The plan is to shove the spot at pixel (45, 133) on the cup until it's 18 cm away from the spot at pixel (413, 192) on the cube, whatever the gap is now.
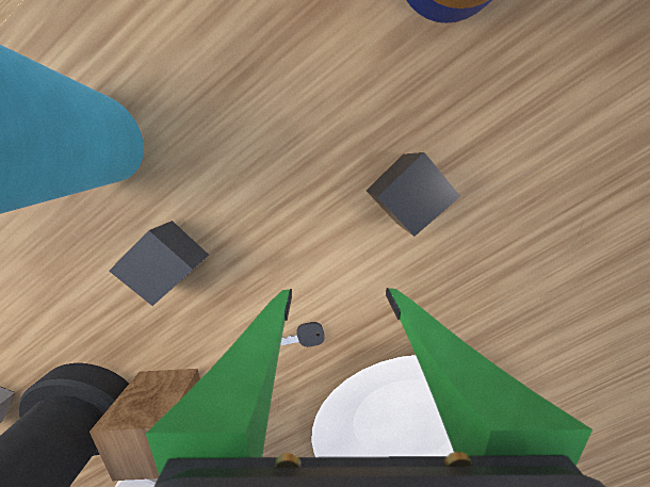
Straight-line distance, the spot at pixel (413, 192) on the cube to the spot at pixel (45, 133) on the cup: 17 cm.
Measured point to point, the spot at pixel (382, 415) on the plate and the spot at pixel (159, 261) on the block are 23.7 cm apart.
